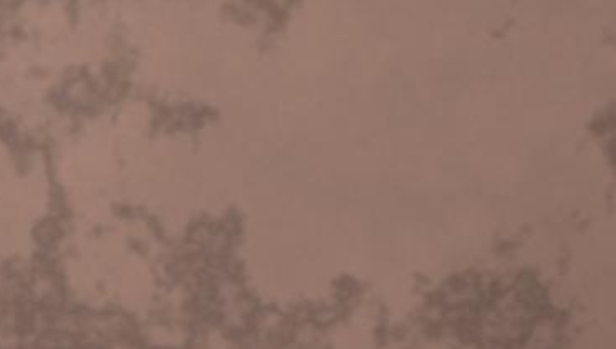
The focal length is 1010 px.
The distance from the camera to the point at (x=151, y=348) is 17.8 cm.
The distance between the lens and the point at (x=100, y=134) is 16.9 cm.
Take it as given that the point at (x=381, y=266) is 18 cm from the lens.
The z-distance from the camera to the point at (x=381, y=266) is 18 cm.
